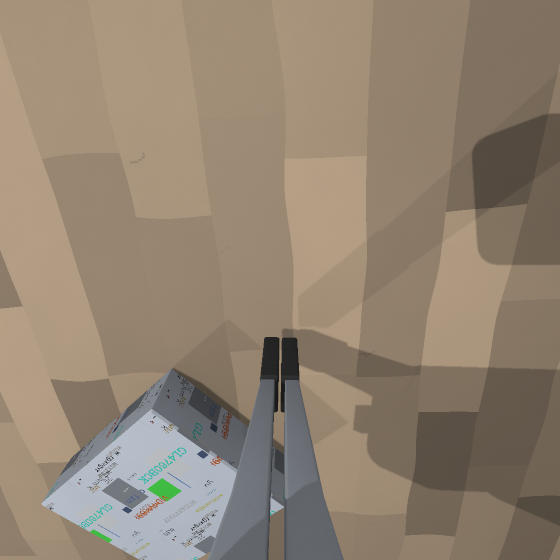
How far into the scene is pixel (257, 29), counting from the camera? 102 mm.
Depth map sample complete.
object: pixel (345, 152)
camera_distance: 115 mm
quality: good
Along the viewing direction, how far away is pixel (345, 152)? 115 mm.
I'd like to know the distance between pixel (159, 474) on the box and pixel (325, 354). 84 mm.
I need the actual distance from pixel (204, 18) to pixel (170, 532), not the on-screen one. 201 mm.
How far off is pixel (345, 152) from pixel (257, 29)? 44 mm.
